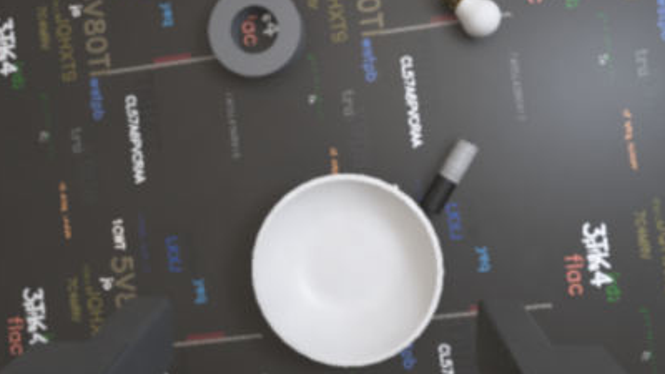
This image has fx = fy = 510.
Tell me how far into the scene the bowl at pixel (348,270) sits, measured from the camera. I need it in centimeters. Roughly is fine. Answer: 34 centimeters.
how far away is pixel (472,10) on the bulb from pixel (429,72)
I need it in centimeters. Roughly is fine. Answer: 5 centimeters.
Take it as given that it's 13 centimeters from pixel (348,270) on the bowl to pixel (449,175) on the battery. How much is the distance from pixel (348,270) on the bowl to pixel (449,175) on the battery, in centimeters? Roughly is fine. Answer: 13 centimeters.
